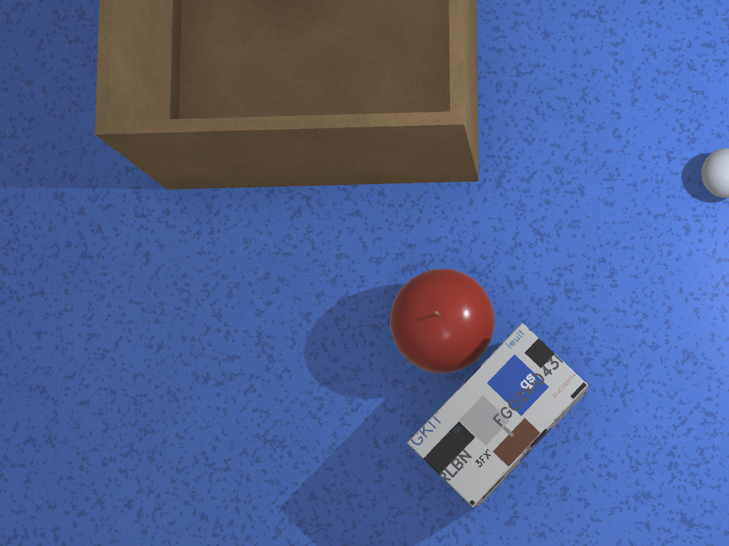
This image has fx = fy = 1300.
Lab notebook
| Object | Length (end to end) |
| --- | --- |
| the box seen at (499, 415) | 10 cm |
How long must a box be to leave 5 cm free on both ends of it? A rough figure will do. 20 cm
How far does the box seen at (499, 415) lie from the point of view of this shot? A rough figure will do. 78 cm
